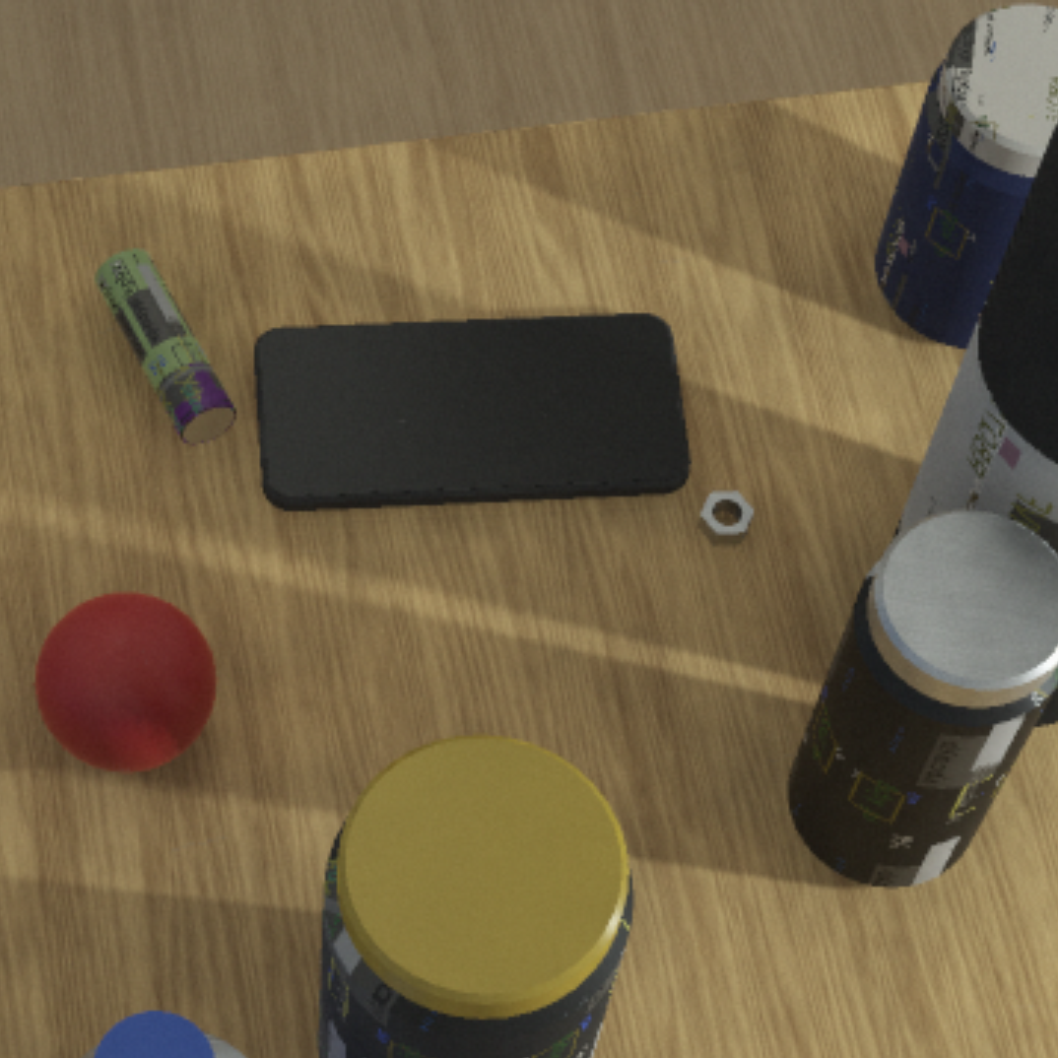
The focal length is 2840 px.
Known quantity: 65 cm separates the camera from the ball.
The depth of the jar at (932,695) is 59.5 cm.
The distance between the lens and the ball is 65 cm.
